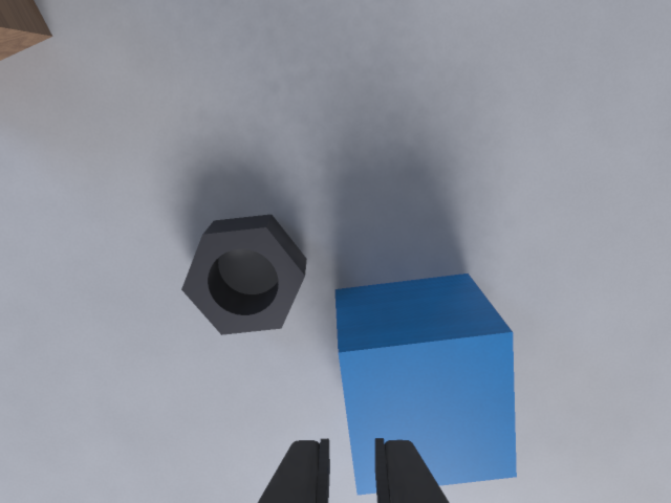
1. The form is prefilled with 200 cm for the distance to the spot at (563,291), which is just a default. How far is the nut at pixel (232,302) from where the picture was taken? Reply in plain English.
About 17 cm from the camera.
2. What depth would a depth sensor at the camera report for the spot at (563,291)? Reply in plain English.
Roughly 18.1 cm.
